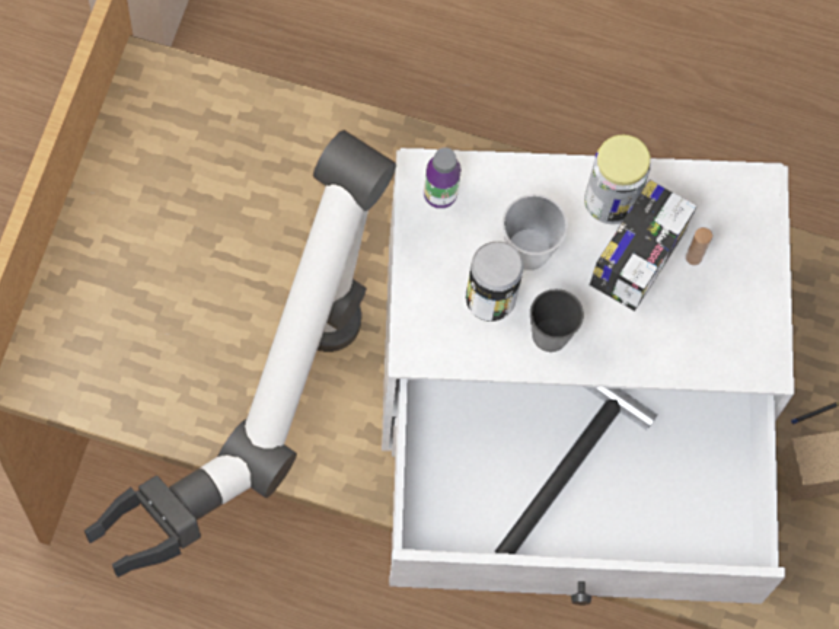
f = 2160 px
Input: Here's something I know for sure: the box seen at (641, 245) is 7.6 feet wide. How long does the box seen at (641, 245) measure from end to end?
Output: I'd put the box seen at (641, 245) at 0.5 feet.
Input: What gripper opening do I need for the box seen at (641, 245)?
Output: About 0.2 feet, going by the photo. Is 7.6 feet a typo?
